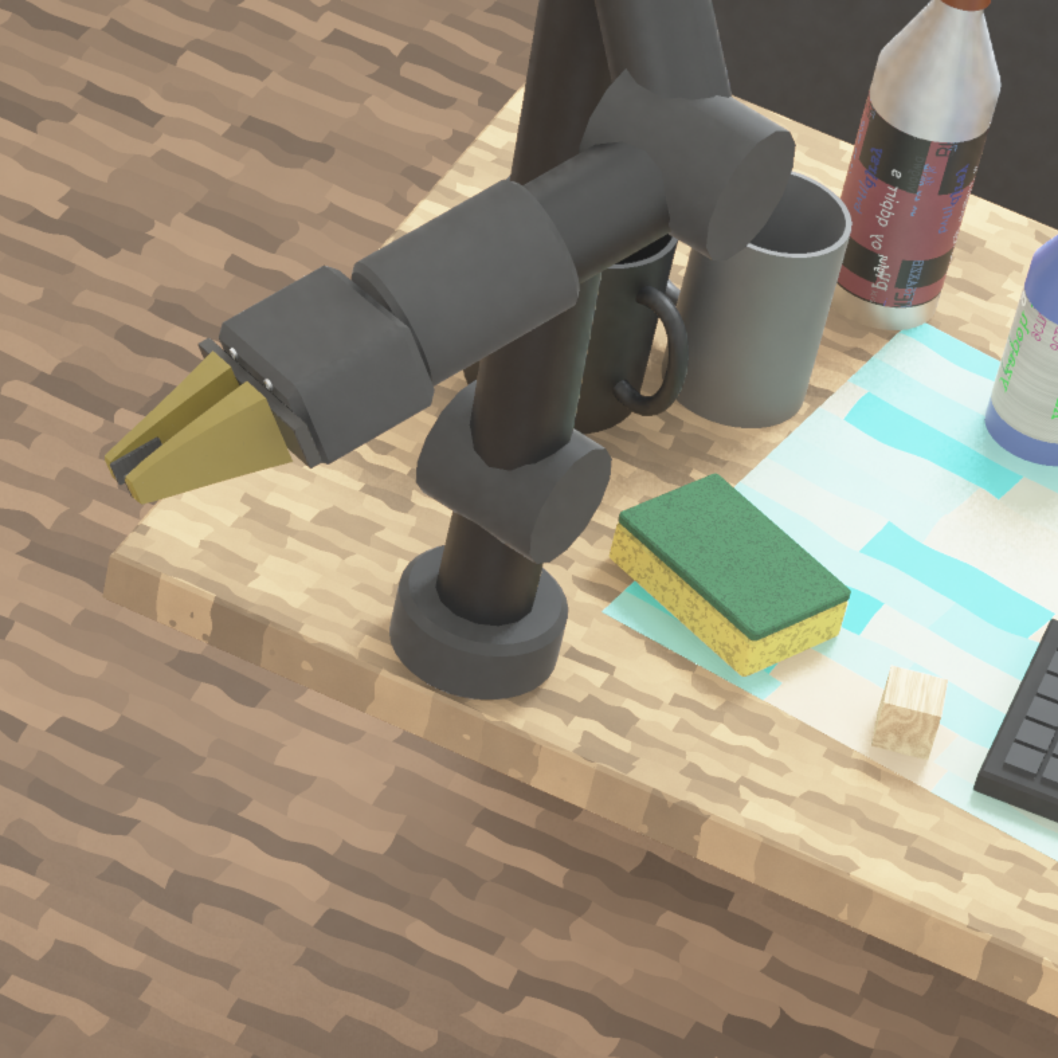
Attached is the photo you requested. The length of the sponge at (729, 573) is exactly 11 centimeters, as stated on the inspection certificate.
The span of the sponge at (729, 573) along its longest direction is 11 centimeters.
